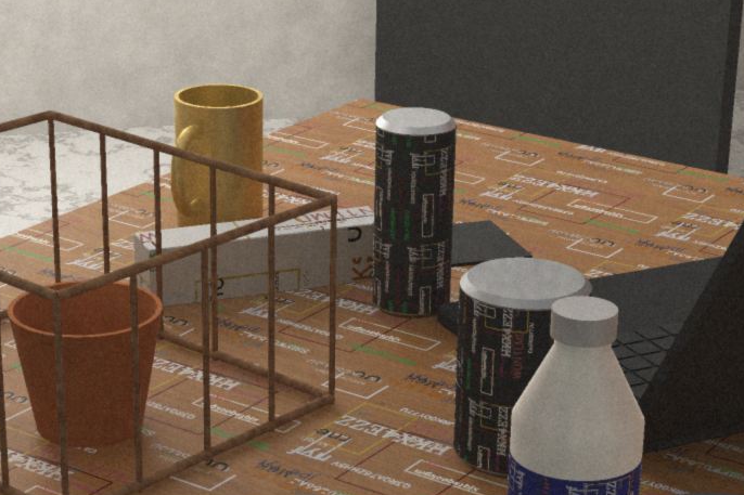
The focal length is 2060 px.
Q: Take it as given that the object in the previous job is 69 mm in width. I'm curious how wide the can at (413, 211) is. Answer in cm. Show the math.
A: Depth ≈ 136.3 cm
Edge pixels: (375, 212), (453, 213)
Span in pixels = √((453 − 375)² + (213 − 212)²) = 78 px
True span = depth × span in pixels / focal length = 136.3 × 78 / 2060 = 5.2 cm
